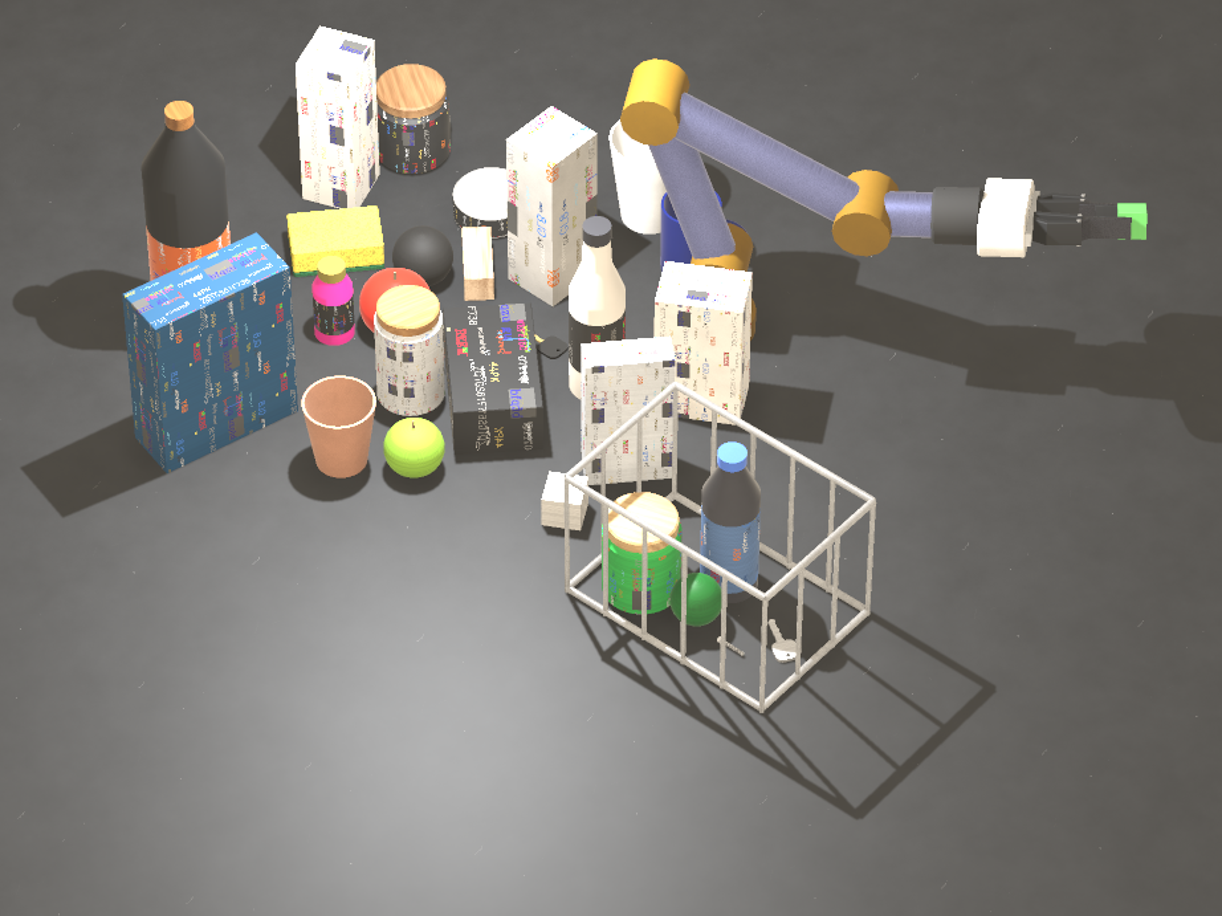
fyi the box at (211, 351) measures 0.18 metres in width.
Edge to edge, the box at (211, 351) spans 0.18 metres.
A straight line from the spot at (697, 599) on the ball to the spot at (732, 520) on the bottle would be 0.09 metres long.
